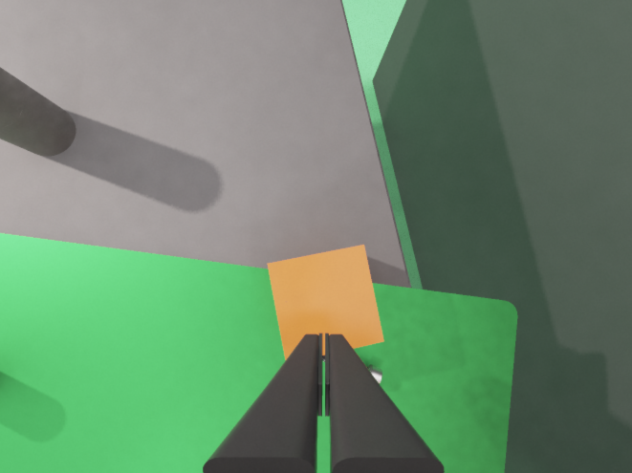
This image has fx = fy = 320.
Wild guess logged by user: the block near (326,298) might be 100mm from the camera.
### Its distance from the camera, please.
155mm

